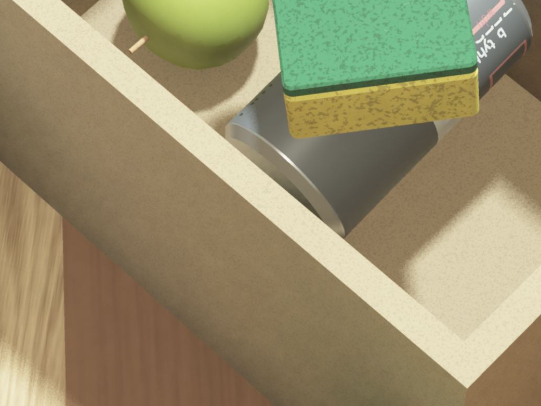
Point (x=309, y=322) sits 82.9cm from the camera.
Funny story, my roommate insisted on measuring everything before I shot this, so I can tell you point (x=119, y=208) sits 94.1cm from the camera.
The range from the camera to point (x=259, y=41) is 105.3cm.
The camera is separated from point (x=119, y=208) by 94.1cm.
